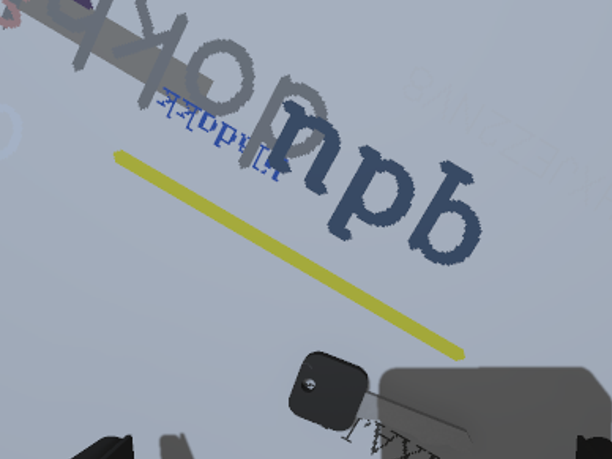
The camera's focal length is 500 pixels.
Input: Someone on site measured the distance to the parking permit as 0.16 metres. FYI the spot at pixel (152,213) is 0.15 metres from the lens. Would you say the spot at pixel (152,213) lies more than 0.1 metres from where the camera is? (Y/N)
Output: Y.
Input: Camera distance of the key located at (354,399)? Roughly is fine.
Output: Around 0.14 metres.
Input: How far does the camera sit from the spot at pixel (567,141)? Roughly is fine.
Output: Around 0.13 metres.
